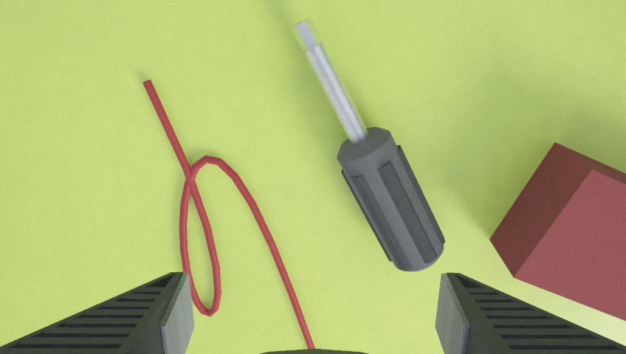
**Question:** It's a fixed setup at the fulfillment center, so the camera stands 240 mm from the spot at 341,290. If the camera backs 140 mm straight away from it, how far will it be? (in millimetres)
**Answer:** Going by the figure you gave, it's 380 mm.

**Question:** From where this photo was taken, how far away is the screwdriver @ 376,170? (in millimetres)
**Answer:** It's 187 mm away.

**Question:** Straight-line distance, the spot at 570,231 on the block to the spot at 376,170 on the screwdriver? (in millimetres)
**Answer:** Straight line: 81 mm.

